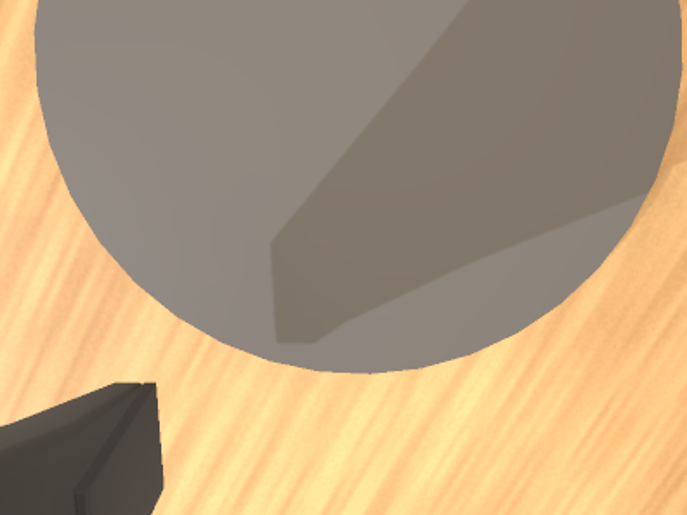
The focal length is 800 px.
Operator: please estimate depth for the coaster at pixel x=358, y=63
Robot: 12.5cm
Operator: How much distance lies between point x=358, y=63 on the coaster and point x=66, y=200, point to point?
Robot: 5.5cm
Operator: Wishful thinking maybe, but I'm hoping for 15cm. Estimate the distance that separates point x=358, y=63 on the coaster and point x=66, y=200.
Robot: 5.5cm
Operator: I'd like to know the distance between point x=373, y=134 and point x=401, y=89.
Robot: 0.8cm
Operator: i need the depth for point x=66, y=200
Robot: 13.8cm
